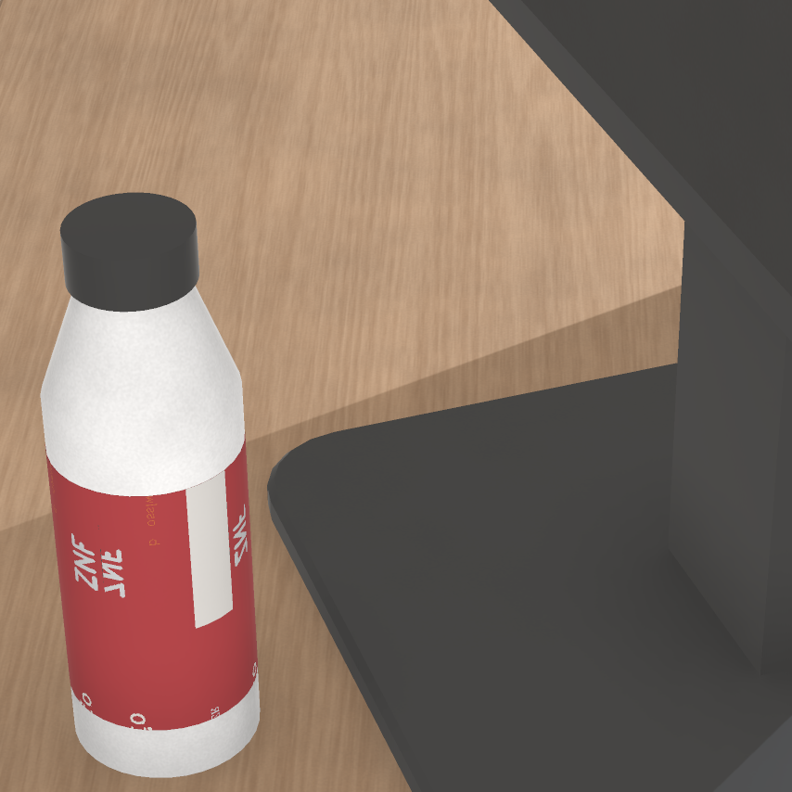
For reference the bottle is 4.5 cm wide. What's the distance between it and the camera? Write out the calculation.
Real span ≈ 4.5 cm (given)
Endpoints: (50, 494), (247, 475)
Span in pixels = √((247 − 50)² + (494 − 475)²) = 198 px
Focal length ≈ 2680 px
Depth = focal length × real span ÷ span in pixels = 2680 × 4.5 ÷ 198 = 60.9 cm
